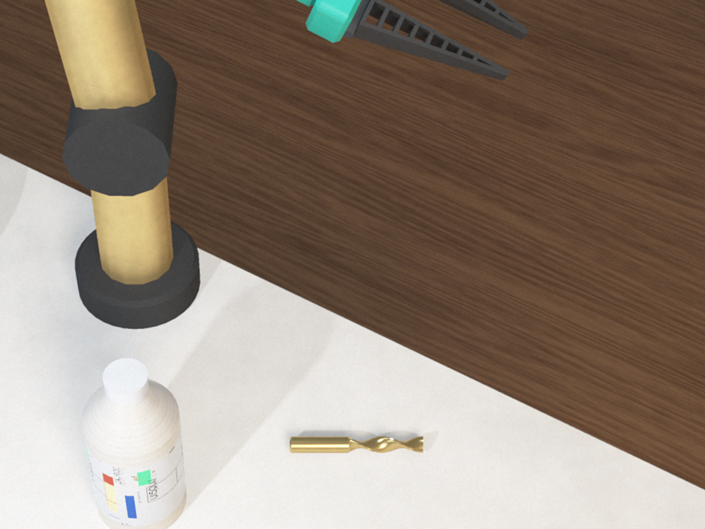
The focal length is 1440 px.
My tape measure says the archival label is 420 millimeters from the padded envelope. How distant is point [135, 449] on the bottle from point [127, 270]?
219 millimeters.
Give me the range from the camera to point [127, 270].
1153 millimeters.
